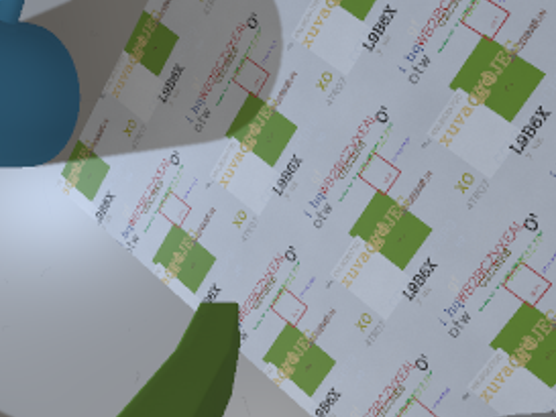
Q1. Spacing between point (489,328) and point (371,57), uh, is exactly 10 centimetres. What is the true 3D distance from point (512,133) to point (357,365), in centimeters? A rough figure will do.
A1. I get 10 centimetres.

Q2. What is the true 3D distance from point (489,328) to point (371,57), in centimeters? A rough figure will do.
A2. 10 centimetres

